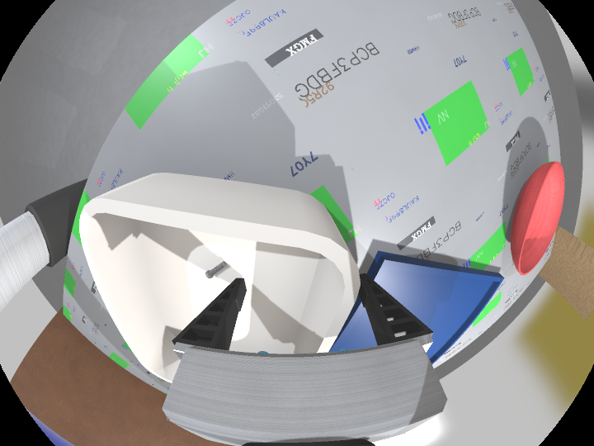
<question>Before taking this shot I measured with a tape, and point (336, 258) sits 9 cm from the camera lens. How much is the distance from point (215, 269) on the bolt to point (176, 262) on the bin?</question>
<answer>4.1 cm.</answer>
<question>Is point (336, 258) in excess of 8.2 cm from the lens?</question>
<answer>Yes.</answer>
